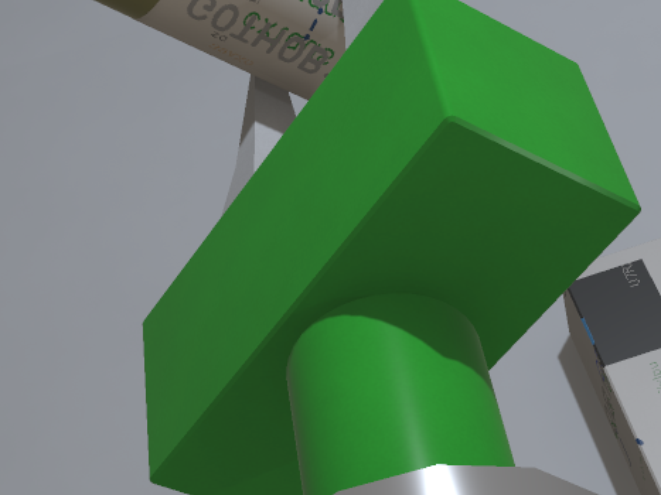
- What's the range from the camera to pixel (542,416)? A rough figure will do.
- 56 cm
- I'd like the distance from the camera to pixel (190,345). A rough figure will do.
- 34 cm
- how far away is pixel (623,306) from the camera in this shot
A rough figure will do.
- 53 cm
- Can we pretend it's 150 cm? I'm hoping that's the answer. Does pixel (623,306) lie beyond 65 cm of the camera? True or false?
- false
